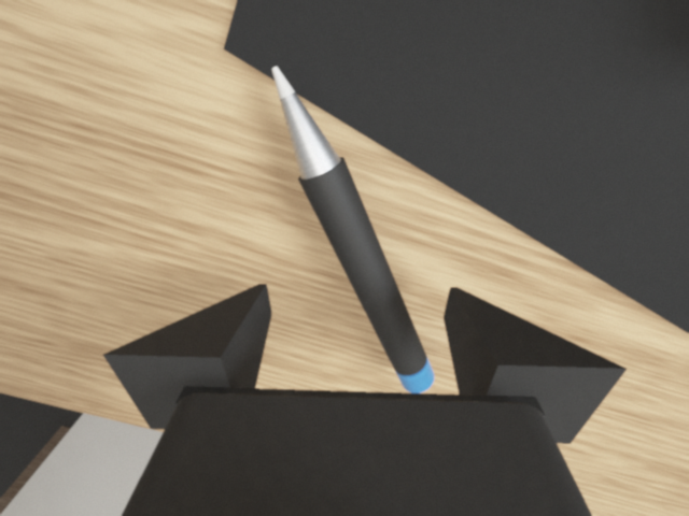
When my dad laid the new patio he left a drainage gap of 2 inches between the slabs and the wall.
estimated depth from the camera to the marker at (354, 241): 4 inches
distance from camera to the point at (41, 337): 7 inches
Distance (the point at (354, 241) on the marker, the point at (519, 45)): 3 inches
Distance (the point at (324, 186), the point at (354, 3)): 2 inches
